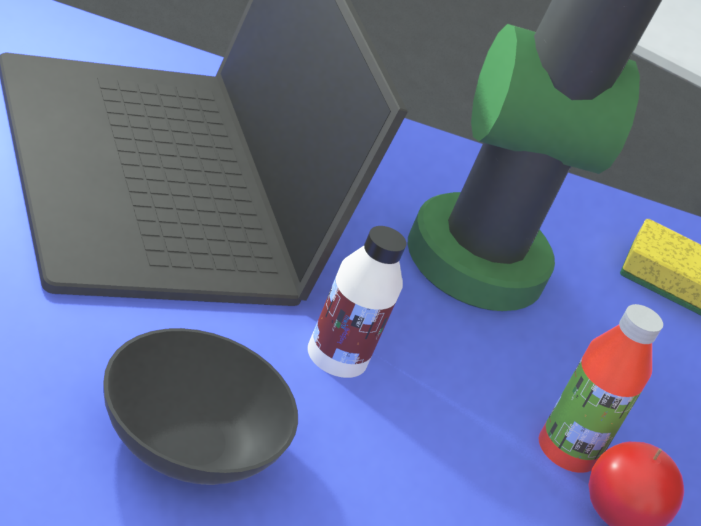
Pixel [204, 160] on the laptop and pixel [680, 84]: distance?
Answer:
2671 millimeters
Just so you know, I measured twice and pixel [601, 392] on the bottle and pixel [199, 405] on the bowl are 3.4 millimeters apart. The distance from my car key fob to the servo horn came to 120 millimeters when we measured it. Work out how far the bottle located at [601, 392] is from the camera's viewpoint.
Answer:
1165 millimeters
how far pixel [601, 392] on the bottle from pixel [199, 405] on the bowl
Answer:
That 3.4 millimeters doesn't fit this picture. I'd estimate 307 millimeters.
